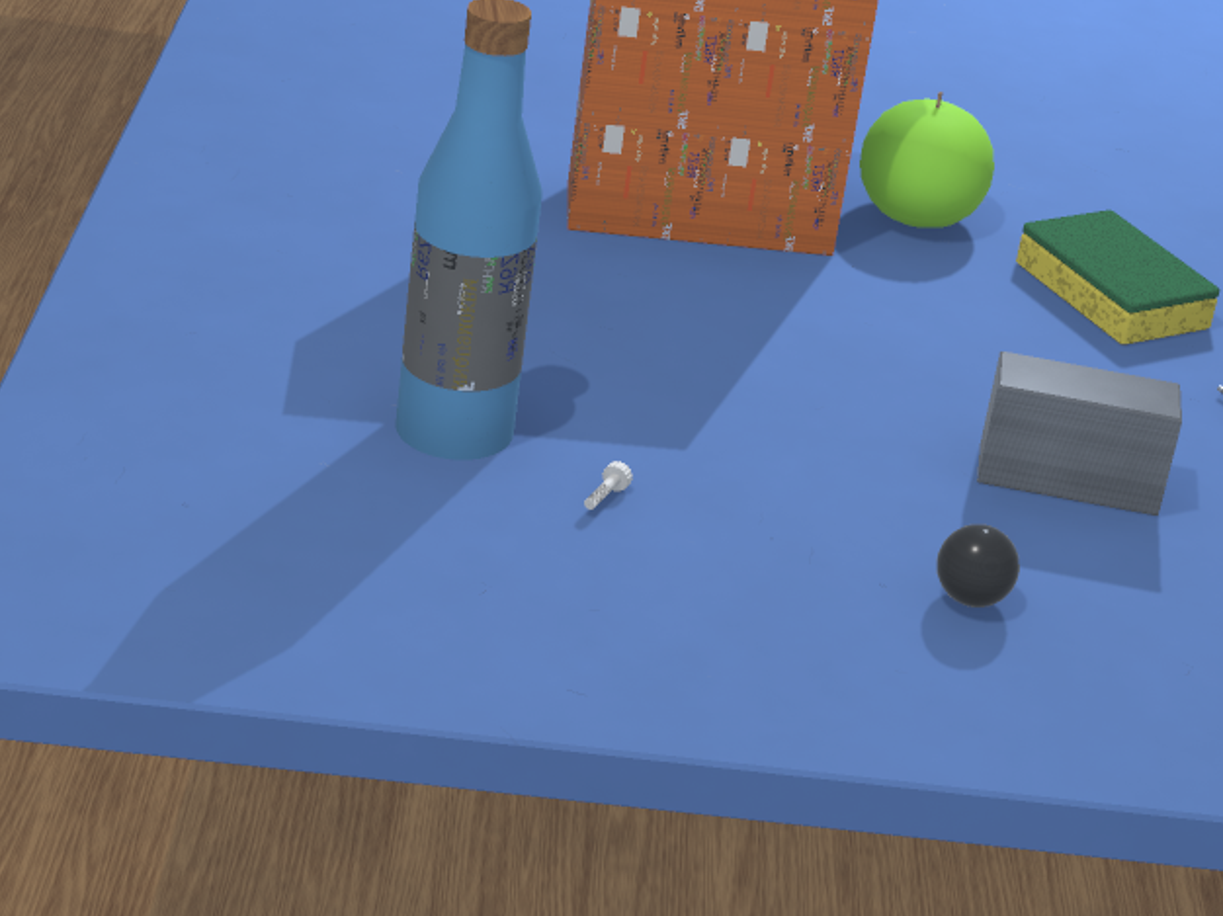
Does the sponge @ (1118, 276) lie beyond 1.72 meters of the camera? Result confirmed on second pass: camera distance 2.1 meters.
yes
